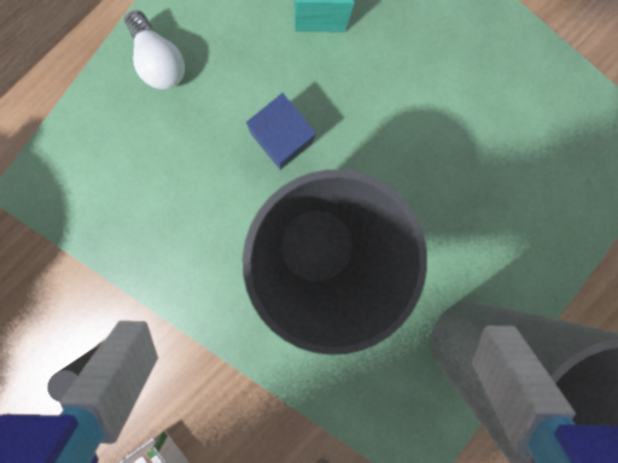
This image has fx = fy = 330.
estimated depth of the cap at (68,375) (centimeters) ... 16.8
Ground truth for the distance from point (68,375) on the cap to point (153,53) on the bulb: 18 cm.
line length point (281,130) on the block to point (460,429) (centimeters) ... 23.1
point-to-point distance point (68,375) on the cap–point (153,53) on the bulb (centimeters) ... 18
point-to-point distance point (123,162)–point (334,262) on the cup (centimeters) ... 14.6
